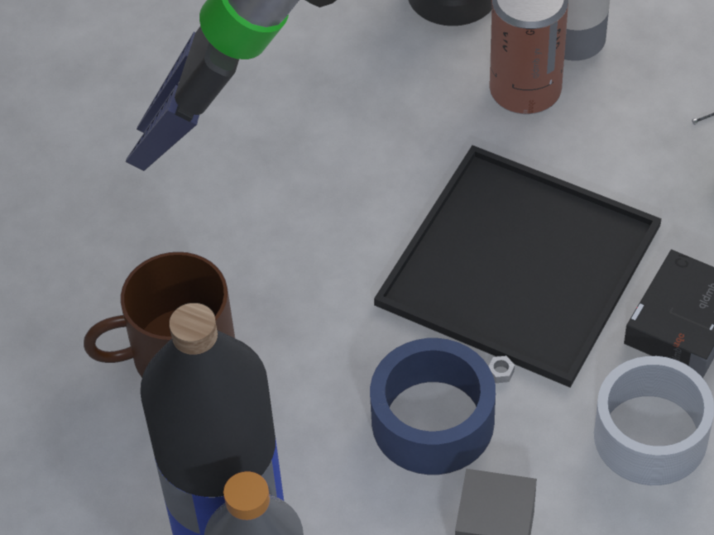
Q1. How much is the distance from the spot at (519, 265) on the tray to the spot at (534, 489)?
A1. roughly 0.25 m

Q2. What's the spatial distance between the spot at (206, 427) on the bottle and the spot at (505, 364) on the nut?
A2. roughly 0.38 m

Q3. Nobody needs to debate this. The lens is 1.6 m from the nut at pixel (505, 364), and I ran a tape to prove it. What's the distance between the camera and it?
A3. 1.6 m

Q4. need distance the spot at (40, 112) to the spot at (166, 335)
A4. roughly 0.27 m

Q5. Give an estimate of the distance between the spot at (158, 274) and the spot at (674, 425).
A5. roughly 0.43 m

